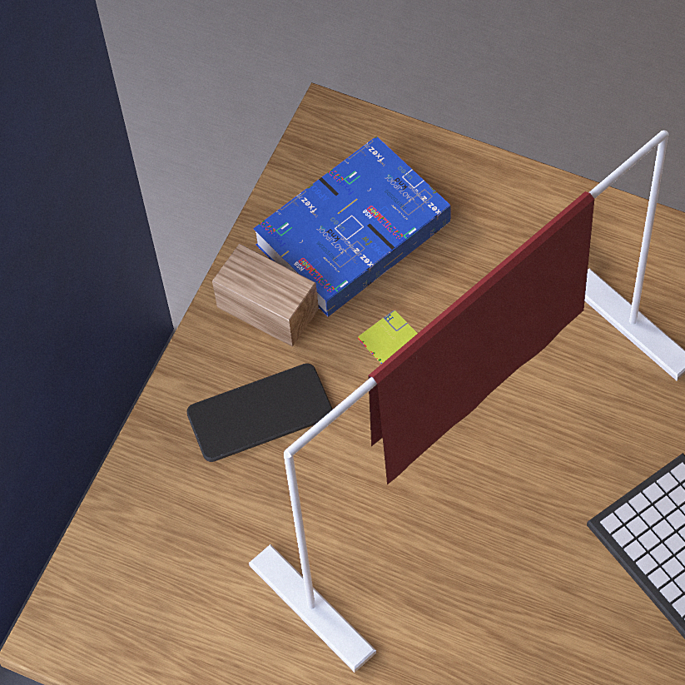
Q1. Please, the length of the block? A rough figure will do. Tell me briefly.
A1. It's 11 cm long.

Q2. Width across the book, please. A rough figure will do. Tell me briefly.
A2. 18 cm, roughly.

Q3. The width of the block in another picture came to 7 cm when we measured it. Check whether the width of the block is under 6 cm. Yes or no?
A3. no

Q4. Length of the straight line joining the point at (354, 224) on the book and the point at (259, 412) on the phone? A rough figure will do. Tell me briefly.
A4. Roughly 24 cm in a straight line.

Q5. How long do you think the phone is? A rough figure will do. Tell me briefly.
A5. Approximately 15 cm.

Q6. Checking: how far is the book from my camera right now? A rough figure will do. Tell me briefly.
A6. About 231 cm.

